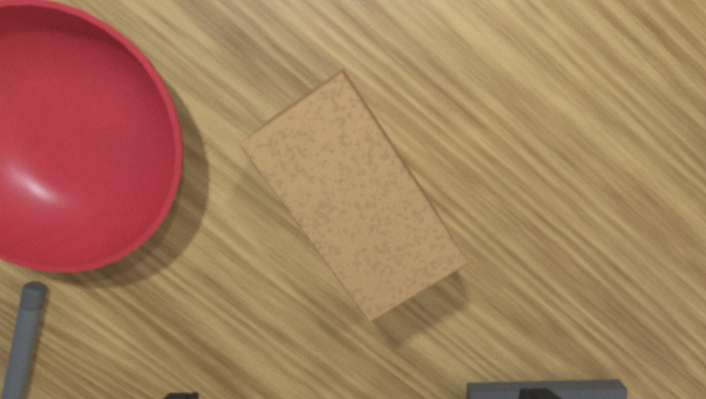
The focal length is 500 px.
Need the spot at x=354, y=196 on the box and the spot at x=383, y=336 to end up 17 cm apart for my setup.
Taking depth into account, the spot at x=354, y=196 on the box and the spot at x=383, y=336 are 15 cm apart.
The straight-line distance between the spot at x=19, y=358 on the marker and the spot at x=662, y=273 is 38 cm.
